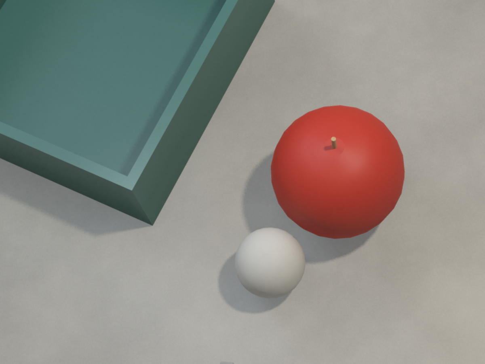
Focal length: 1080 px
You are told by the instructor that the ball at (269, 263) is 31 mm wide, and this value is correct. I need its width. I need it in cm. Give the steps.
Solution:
Physical size ≈ 3.1 cm (given)
No estimate is needed, so the answer is 3.1 cm.
